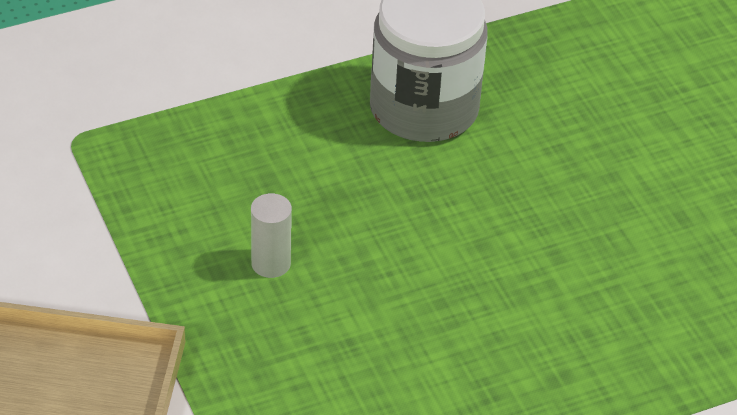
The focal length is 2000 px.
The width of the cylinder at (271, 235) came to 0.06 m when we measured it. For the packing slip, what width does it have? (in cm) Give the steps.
Physical size = 6.0 cm, as given
Answer: 6.0 cm
